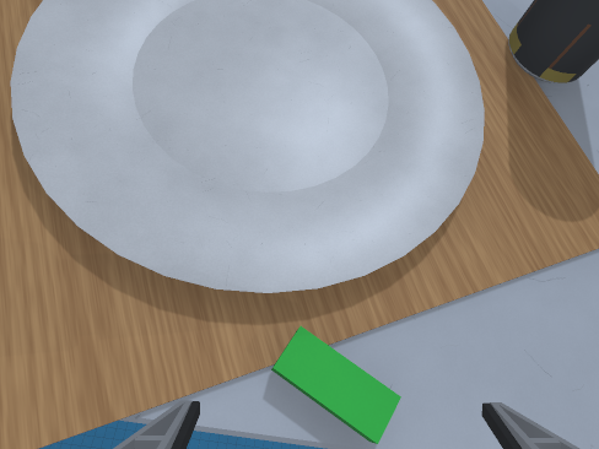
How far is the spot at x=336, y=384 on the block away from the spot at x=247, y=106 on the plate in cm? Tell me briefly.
Around 14 centimetres.

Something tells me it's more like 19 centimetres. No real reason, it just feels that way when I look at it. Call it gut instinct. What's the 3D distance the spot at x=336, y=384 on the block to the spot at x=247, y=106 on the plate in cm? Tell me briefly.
14 centimetres or so.

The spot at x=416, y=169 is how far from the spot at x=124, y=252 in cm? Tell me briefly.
I get 14 centimetres.

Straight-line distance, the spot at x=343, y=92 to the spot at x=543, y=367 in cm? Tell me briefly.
My estimate is 17 centimetres.

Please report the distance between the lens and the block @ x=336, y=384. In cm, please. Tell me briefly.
17 centimetres, roughly.

